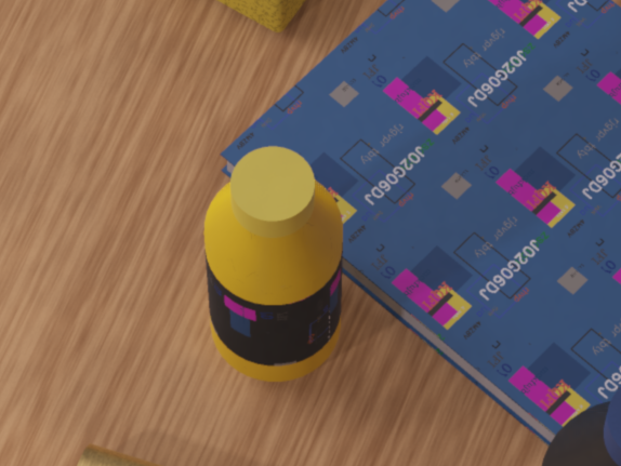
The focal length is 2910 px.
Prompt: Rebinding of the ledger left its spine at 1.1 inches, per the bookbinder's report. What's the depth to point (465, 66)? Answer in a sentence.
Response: Point (465, 66) sits about 46.2 inches away.

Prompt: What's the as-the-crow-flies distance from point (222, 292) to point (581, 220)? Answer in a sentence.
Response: I'd say 6.2 inches.

